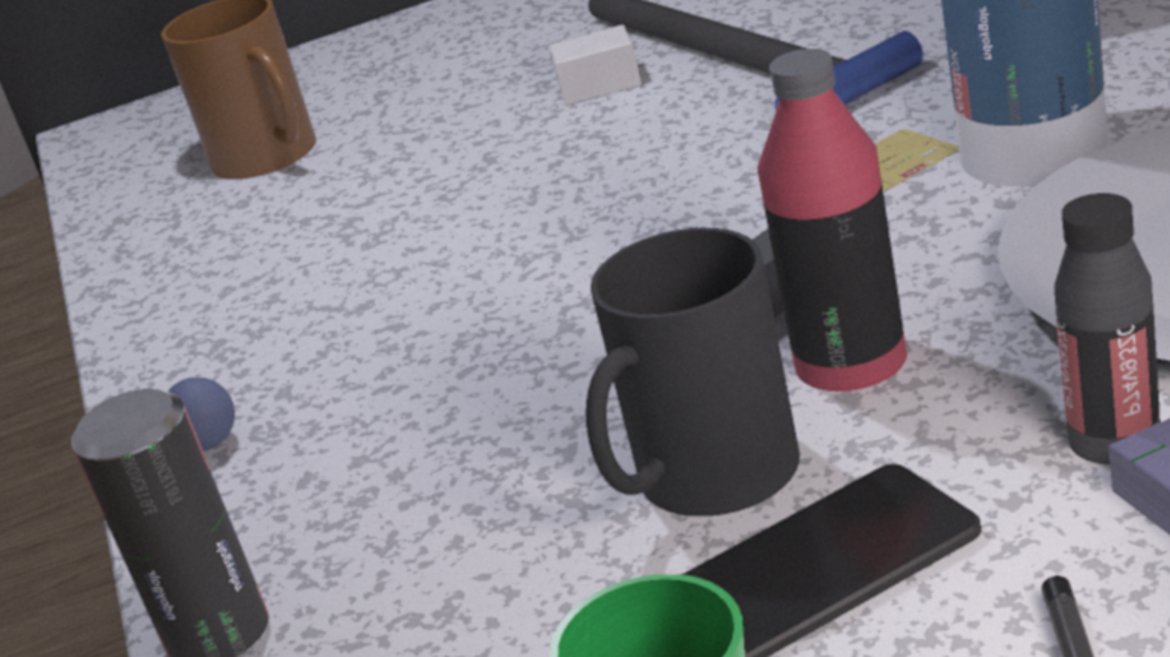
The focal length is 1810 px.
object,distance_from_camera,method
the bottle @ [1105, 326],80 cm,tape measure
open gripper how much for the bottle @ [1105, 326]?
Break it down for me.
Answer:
Depth ~ 80.0 cm (given)
Edge pixels: (1059, 332), (1154, 323)
Span in pixels = sqrt((1154 - 1059)**2 + (332 - 323)**2) = 95 px
Actual span = depth * span in pixels / focal length = 80.0 * 95 / 1810 = 4.2 cm
